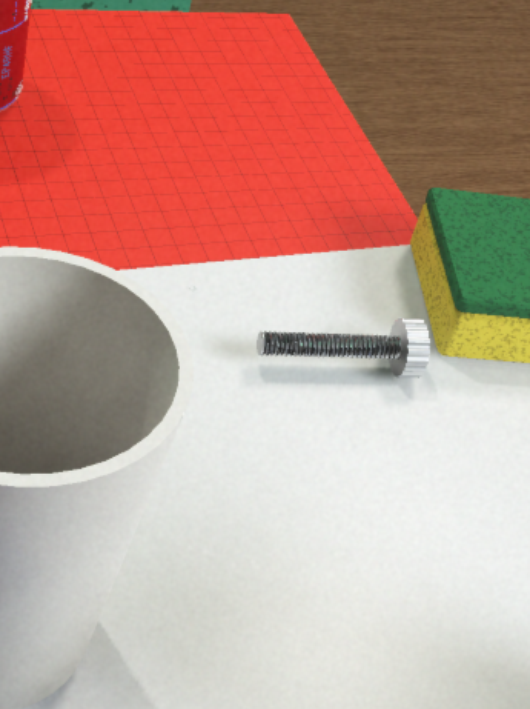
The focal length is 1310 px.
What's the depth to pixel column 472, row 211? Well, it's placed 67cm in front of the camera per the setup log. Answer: 67cm
